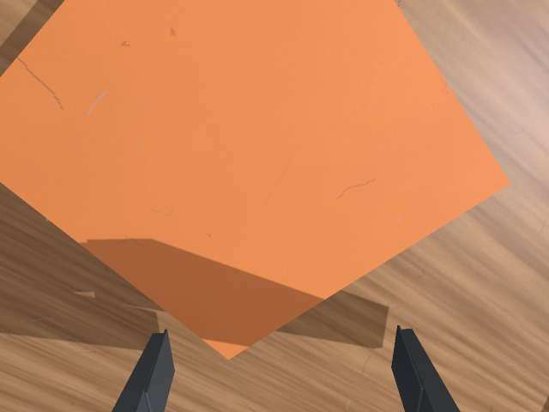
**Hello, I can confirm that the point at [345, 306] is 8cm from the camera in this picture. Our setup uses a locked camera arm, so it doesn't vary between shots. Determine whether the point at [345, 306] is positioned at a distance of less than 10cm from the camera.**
yes

